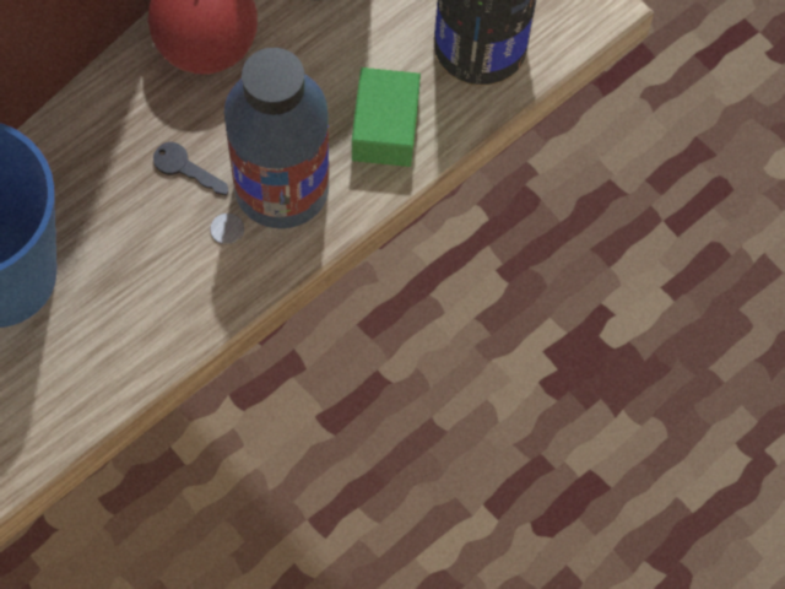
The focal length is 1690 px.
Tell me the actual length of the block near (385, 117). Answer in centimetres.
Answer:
around 5.2 cm
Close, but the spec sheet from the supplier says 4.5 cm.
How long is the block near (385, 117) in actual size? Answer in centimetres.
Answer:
It's 4.5 cm long.
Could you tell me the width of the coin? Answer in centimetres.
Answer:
1.5 cm
